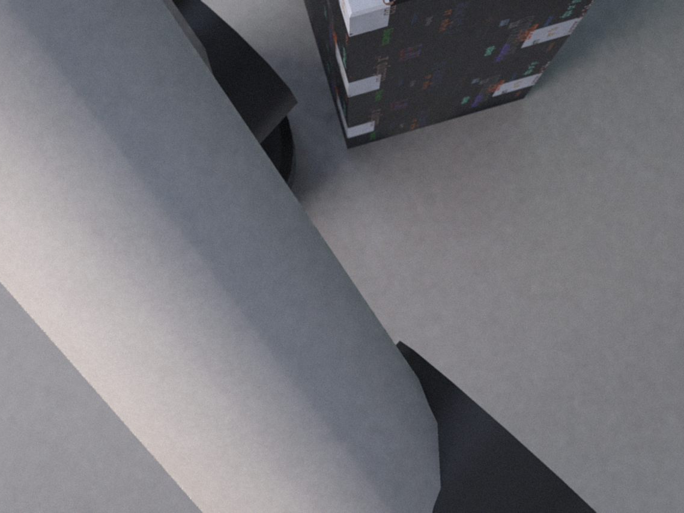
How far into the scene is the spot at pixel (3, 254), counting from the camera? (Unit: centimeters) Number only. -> 16.5
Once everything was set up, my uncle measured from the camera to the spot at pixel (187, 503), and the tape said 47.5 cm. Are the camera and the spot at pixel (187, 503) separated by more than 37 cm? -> yes
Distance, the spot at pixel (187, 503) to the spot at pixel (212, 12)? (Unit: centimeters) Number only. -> 20.5
